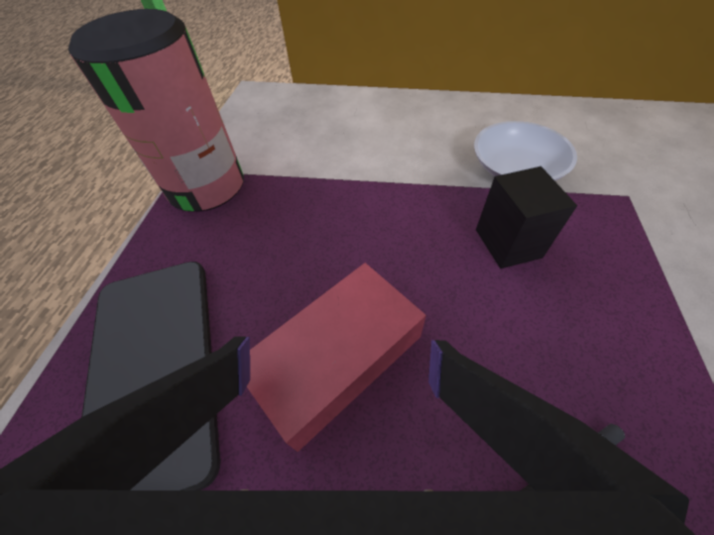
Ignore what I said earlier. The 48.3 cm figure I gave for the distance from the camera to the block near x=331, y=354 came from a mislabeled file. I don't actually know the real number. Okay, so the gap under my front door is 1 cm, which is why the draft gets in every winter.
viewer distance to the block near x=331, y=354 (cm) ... 17.8
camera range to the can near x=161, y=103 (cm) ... 20.9
